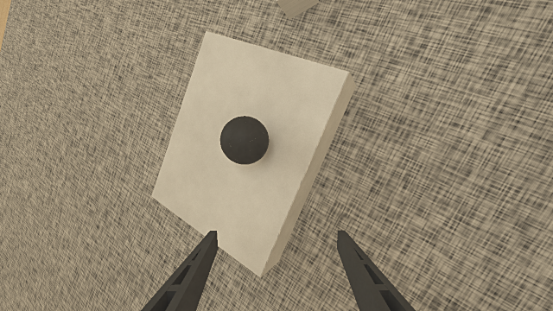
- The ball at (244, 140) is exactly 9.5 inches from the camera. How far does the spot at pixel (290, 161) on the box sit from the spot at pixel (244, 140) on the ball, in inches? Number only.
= 2.4
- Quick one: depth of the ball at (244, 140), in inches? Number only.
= 9.5
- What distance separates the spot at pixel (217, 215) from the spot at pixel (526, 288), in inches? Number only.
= 12.7
